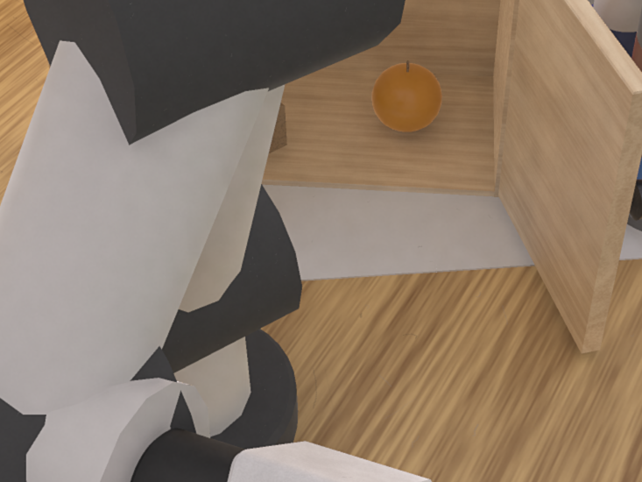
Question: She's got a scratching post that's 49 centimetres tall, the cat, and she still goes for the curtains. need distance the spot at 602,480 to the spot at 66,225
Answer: 44.2 centimetres

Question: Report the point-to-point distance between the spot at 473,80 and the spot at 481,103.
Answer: 3.5 centimetres

